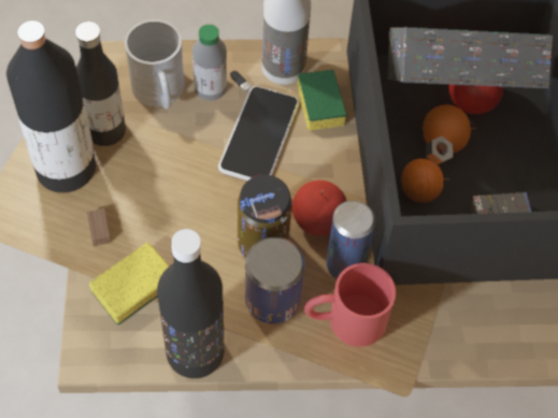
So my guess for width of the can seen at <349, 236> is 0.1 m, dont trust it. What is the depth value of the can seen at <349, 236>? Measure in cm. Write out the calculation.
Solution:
True span ≈ 5.1 cm
Edge pixels: (330, 237), (370, 243)
Span in the image = √((370 - 330)² + (243 - 237)²) = 40 px
Focal length ≈ 1030 px
Distance from the camera = focal length · true span / span in the image = 1030 · 5.1 / 40 = 131.3 cm
